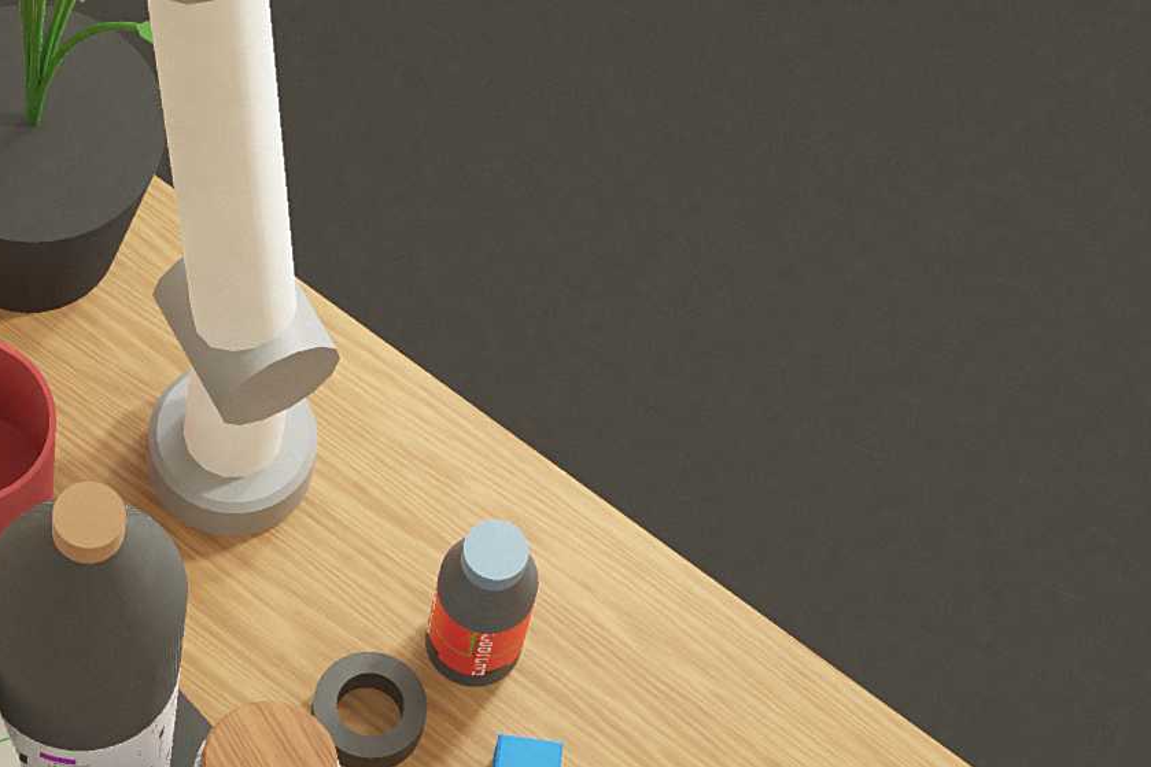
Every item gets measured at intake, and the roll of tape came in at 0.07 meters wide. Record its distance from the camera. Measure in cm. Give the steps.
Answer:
Real size = 7.0 cm (as stated)
Opposite edges: (329, 733), (420, 683)
Apparent size = sqrt((420 - 329)**2 + (733 - 683)**2) = 104 px
Focal length ~ 5040 px
Depth = focal length * real size / apparent size = 5040 * 7.0 / 104 = 339.2 cm
